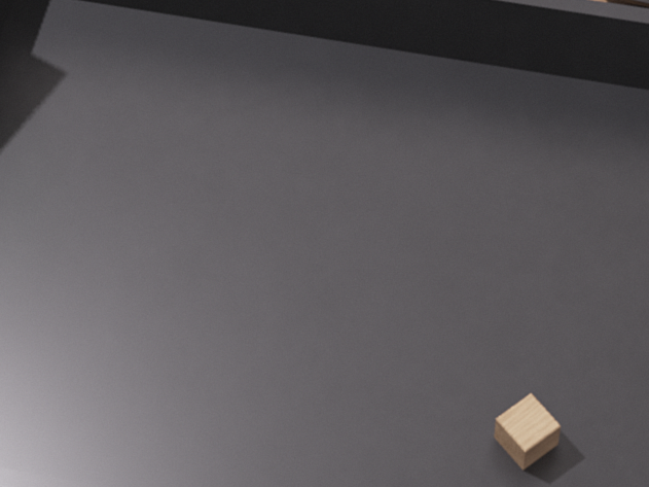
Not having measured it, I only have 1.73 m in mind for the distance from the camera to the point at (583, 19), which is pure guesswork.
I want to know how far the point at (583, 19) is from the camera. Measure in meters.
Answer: Approx. 1.27 m.
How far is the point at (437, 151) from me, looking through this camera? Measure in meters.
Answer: Approx. 1.3 m.
